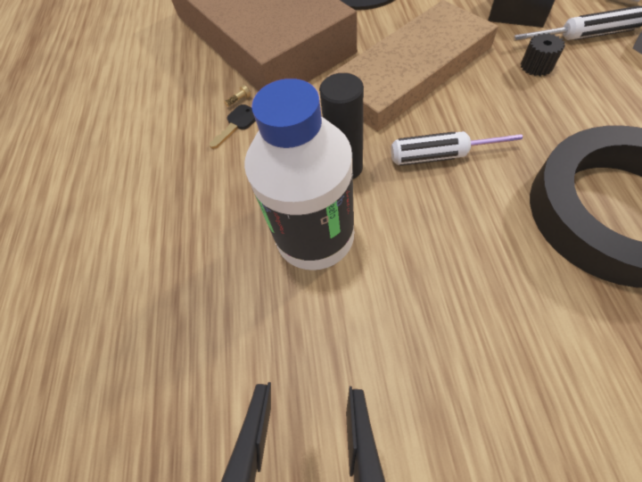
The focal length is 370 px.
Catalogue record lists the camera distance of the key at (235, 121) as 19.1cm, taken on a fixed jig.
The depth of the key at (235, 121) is 19.1cm.
